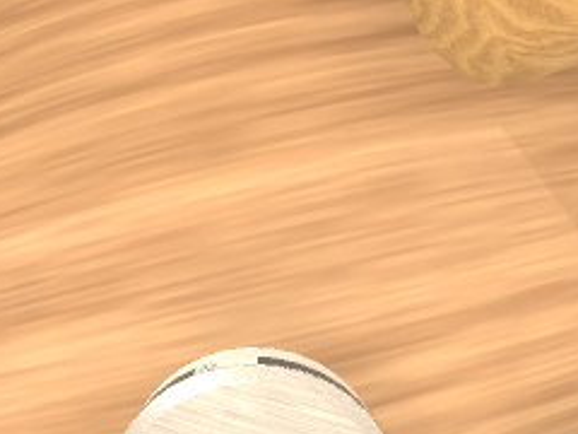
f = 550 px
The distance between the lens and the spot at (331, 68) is 0.178 meters.
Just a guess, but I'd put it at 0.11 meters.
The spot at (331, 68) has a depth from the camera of 0.178 meters.
